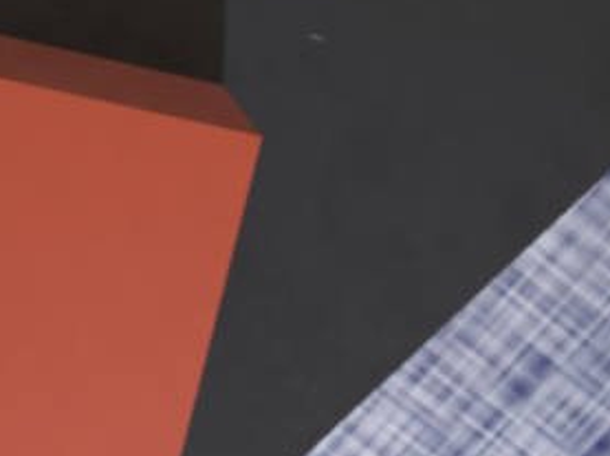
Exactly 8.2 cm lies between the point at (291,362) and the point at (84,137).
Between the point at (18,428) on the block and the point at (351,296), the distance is 7.7 cm.
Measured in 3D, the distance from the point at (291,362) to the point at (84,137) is 8.2 cm.
